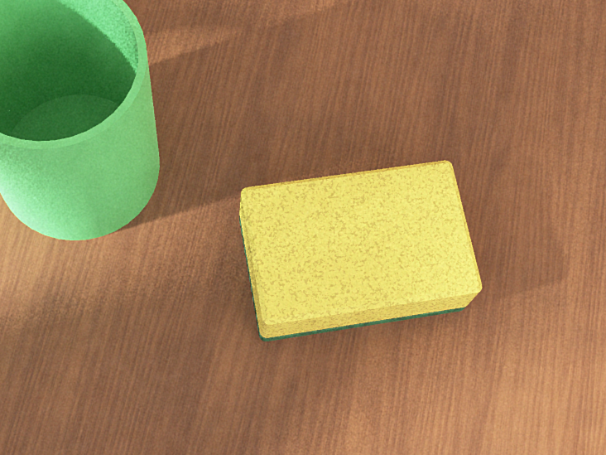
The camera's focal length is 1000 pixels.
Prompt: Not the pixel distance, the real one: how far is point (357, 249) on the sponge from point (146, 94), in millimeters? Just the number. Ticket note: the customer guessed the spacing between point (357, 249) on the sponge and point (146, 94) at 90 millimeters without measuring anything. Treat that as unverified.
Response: 107

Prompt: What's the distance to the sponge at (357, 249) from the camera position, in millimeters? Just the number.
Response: 410

